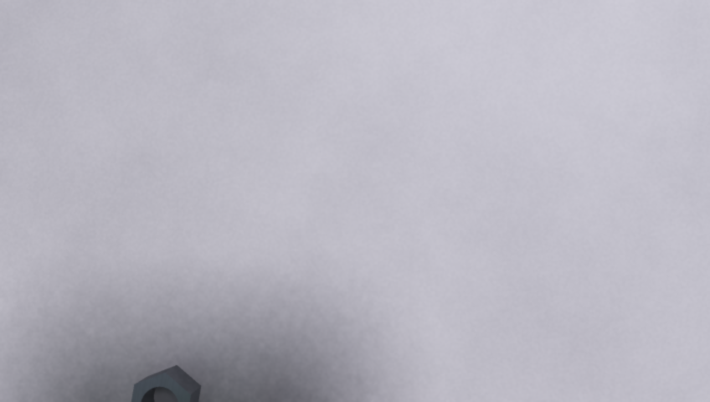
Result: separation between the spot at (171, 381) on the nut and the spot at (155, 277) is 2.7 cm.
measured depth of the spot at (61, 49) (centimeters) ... 14.4
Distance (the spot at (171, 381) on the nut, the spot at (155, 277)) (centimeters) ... 2.7
